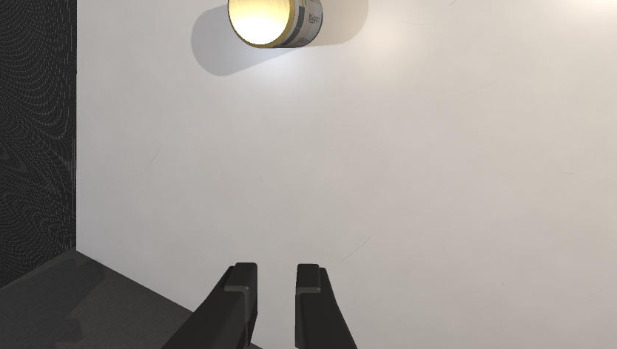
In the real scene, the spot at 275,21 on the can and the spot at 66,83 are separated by 1.736 m, point to point.
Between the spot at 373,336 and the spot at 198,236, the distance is 0.343 m.
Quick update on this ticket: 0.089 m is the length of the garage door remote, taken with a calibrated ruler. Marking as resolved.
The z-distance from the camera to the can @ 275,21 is 0.343 m.
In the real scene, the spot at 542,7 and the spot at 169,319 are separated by 0.742 m, point to point.
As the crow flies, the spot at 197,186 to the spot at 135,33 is 0.251 m.
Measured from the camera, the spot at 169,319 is 0.661 m away.
